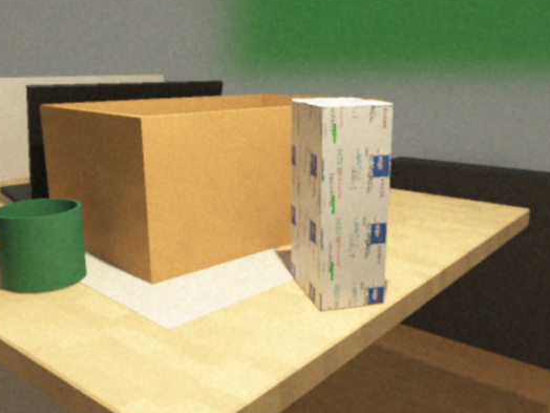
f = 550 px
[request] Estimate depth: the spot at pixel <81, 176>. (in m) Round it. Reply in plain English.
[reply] I'd say 0.65m.
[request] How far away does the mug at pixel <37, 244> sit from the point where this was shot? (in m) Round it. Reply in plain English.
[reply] It's 0.54m away.
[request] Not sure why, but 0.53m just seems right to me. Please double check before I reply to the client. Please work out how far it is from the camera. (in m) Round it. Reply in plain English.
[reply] Somewhere near 0.54m.
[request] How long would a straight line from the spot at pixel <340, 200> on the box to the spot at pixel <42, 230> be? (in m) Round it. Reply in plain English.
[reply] That's roughly 0.29m.
